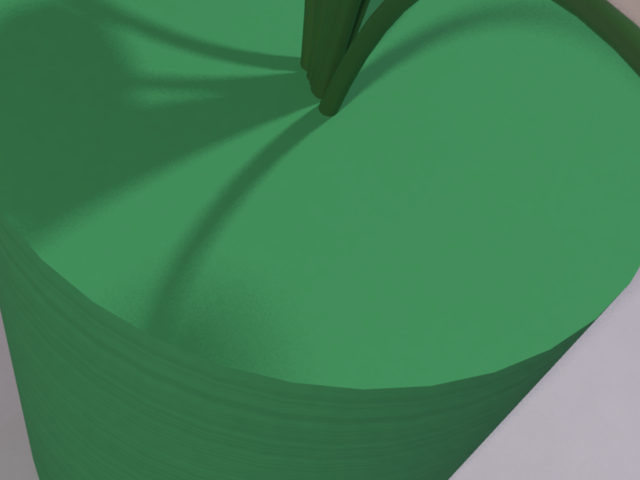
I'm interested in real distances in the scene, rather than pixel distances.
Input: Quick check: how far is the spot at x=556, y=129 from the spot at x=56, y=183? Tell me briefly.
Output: I'd say 0.102 m.
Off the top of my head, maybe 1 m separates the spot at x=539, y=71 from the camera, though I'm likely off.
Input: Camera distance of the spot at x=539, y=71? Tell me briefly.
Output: About 0.348 m from the camera.
